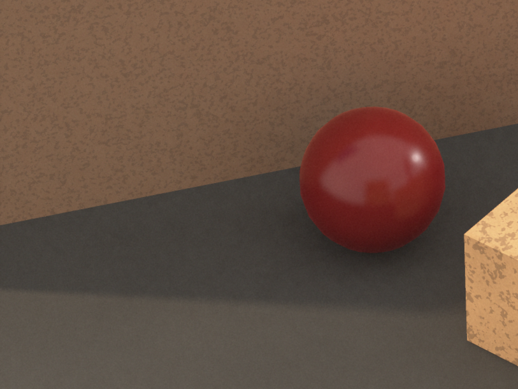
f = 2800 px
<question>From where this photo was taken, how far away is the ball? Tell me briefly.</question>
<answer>It's roughly 79.8 cm from the lens.</answer>
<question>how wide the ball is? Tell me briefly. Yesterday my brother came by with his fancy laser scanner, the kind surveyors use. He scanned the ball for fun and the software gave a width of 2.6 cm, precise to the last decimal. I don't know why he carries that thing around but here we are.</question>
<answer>No need to estimate: it's 2.6 cm.</answer>
